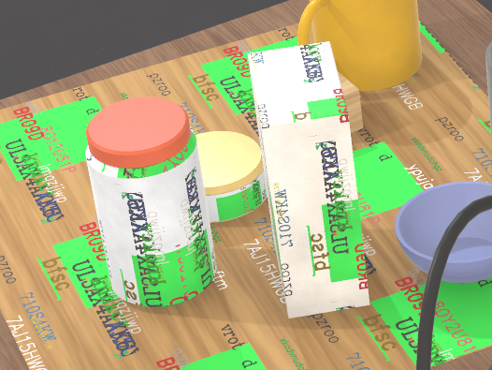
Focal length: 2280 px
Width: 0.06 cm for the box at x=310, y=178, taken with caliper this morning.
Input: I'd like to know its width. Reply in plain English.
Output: Roughly 0.06 meters. The 0.06 cm figure must have the wrong number or unit.
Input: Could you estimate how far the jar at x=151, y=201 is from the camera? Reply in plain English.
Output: About 1.63 meters from the camera.
